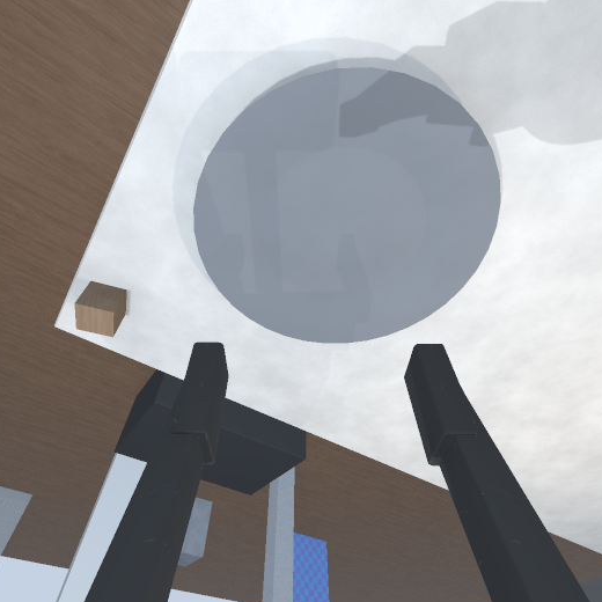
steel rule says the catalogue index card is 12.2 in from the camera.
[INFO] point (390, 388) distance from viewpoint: 18.6 in
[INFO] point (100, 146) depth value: 39.8 in
